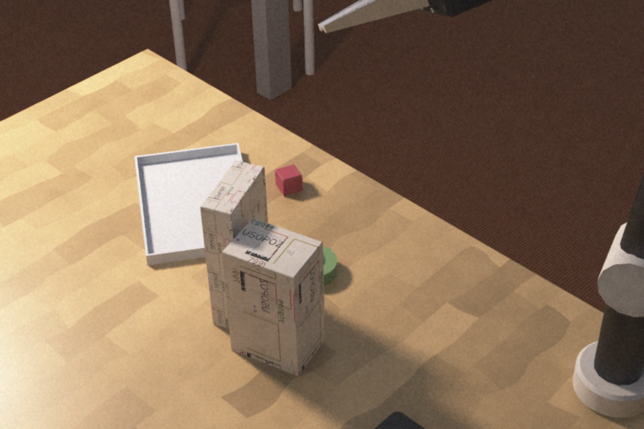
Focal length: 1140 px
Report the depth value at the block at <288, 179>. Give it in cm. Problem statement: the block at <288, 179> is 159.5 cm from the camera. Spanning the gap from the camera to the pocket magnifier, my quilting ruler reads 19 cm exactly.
It's 159.5 cm away.

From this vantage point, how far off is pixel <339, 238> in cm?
154 cm from the camera.

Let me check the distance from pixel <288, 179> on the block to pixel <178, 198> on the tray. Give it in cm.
It comes to 15.8 cm.

